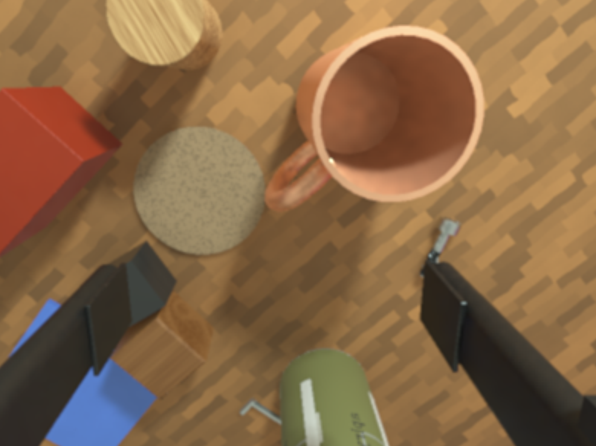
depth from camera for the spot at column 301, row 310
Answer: 32.2 cm
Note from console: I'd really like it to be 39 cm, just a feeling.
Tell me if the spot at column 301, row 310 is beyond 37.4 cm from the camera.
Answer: nope
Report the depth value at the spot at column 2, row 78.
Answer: 26.1 cm
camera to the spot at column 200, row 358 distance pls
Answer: 28.1 cm
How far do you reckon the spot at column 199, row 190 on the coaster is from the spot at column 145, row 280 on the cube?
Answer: 6.6 cm
